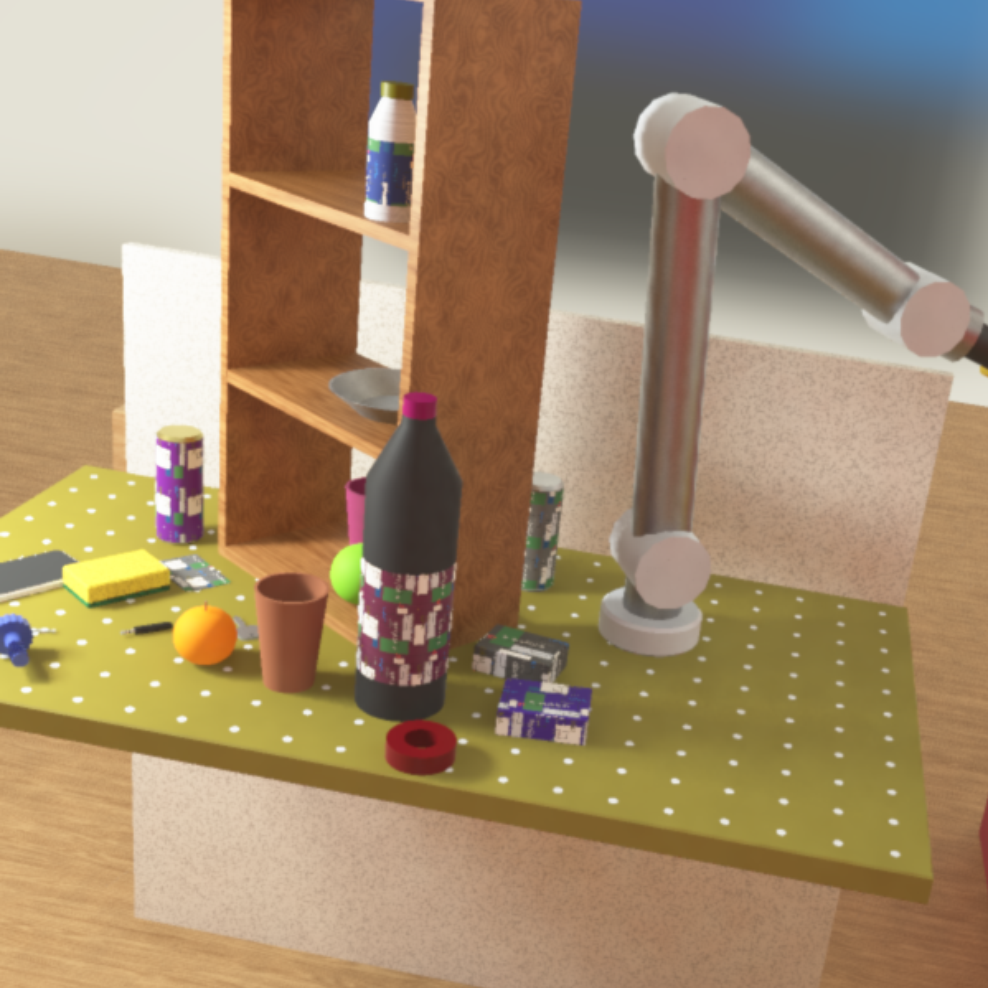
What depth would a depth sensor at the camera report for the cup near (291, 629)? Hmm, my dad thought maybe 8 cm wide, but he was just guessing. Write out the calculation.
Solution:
Real size ≈ 5.7 cm
Edges: (259, 632), (320, 632)
Apparent size = 320 − 259 = 61 px
Focal length ≈ 1380 px
Depth = focal length × real size ÷ apparent size = 1380 × 5.7 ÷ 61 = 129.0 cm
